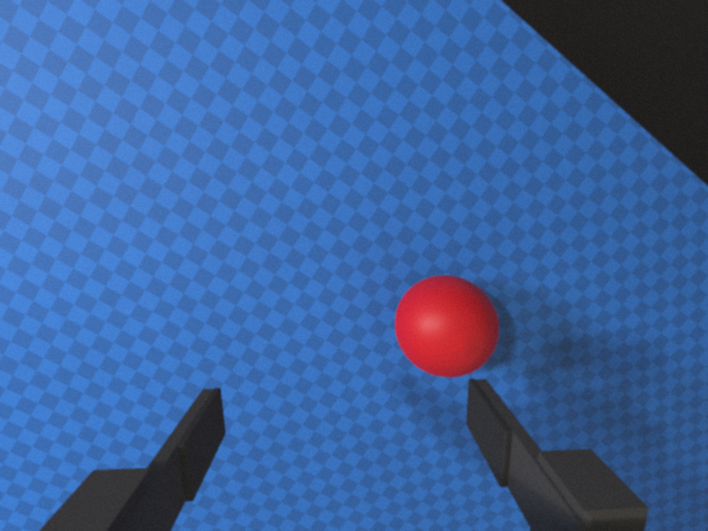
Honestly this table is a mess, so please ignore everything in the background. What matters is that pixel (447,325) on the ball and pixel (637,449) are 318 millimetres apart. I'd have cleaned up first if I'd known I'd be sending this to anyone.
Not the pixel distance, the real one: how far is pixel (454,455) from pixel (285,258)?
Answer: 264 millimetres
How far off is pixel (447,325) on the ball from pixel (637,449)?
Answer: The answer is 318 millimetres.
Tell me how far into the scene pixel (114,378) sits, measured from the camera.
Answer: The camera is 300 millimetres from pixel (114,378).
